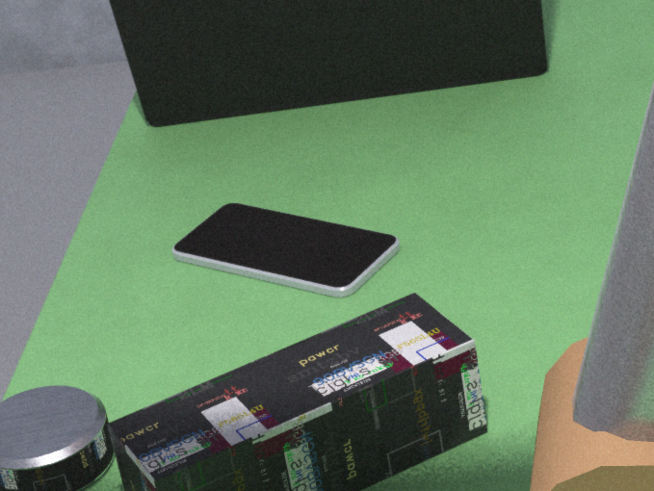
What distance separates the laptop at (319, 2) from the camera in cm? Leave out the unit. 150.5
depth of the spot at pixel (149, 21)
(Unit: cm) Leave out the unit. 151.4
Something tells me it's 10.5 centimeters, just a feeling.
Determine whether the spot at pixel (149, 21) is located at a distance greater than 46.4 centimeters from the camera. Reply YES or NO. YES
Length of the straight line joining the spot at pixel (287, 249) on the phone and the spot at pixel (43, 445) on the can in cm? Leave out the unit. 28.2
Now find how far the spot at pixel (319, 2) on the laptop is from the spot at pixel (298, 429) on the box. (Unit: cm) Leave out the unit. 51
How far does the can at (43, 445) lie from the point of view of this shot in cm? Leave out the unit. 116.3
